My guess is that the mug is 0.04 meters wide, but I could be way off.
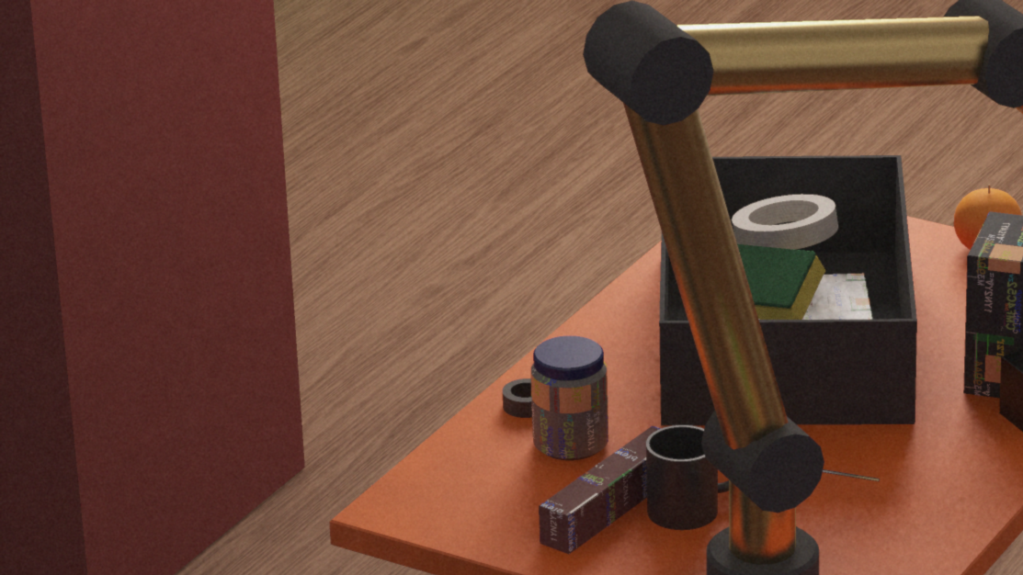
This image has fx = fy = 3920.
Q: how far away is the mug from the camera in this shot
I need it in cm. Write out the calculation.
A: Actual size ≈ 6.8 cm
Edge pixels: (647, 477), (717, 477)
Size in pixels = 717 - 647 = 70 px
Distance = focal length * actual size / size in pixels = 3920 * 6.8 / 70 = 380.8 cm
